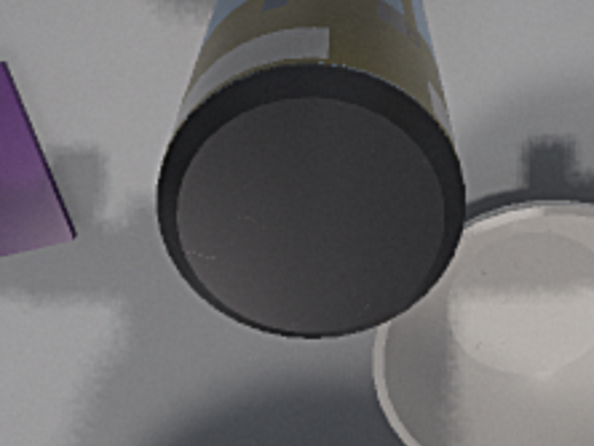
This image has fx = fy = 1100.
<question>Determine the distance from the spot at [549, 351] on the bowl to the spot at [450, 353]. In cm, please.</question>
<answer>about 3.3 cm</answer>
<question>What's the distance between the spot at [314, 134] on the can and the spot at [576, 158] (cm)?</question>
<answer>about 16.8 cm</answer>
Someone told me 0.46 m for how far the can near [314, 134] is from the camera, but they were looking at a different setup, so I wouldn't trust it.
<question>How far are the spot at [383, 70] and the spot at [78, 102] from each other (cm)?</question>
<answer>about 16 cm</answer>
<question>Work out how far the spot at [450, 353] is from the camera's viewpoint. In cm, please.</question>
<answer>about 35.2 cm</answer>
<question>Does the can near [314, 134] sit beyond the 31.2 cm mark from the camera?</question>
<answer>no</answer>
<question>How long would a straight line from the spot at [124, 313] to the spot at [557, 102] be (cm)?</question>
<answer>about 15.1 cm</answer>
